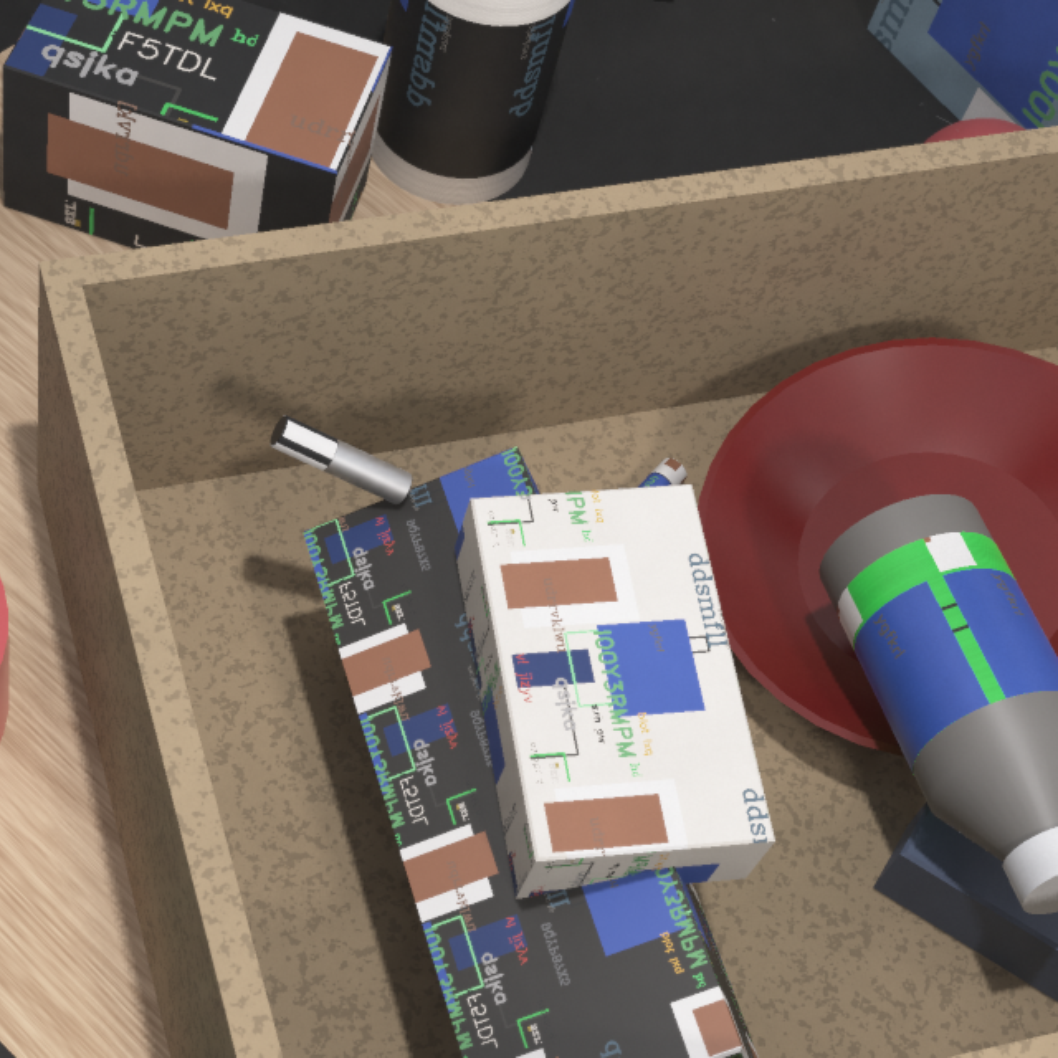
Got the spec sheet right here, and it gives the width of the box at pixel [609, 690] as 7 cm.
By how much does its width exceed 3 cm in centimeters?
4

